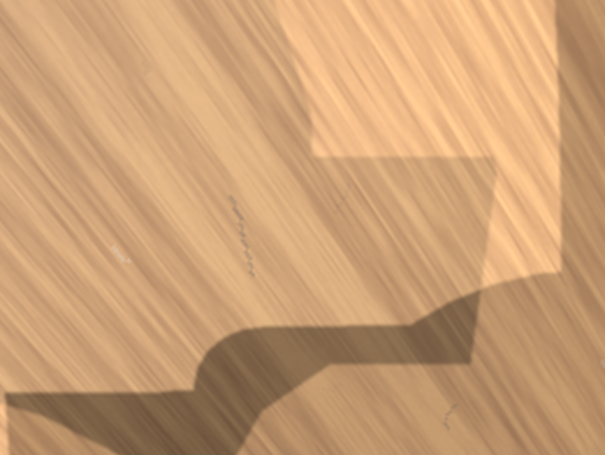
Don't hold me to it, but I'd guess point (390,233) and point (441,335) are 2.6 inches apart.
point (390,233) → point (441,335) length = 0.6 inches
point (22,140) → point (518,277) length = 2.4 inches
